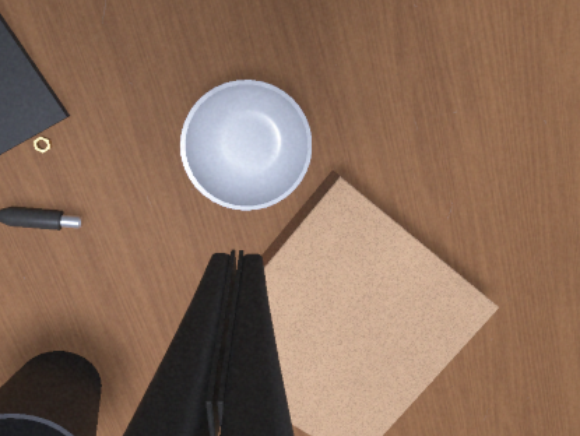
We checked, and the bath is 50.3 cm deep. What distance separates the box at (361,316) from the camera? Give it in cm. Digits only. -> 36.8
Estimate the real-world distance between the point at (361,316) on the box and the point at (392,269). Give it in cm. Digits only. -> 4.5
